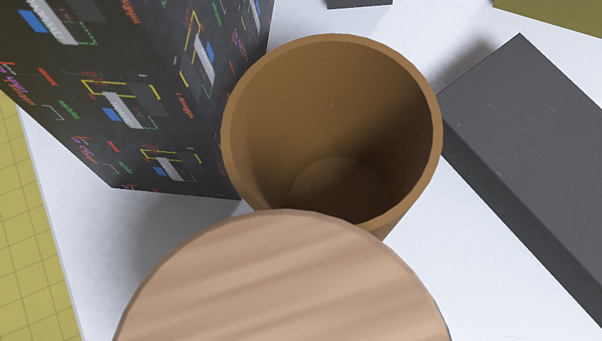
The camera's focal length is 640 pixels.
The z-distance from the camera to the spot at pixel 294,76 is 0.228 metres.
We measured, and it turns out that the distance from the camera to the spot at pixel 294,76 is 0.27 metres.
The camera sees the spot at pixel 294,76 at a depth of 0.27 metres.
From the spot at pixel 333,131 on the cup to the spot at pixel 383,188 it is 0.041 metres.
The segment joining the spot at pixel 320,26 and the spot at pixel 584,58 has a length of 0.146 metres.
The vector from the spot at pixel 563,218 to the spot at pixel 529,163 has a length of 0.029 metres.
